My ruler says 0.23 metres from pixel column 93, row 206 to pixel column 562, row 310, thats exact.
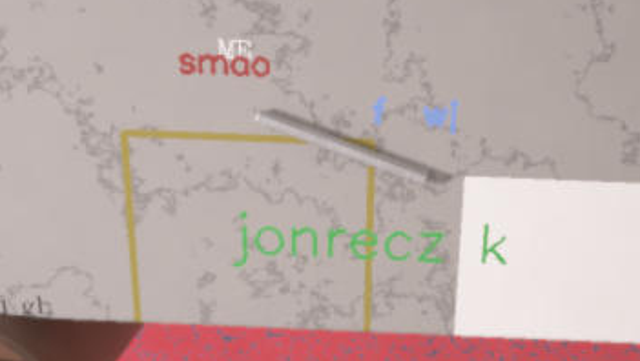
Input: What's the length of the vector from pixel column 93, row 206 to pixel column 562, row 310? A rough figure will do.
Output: It's 0.23 metres, as stated.
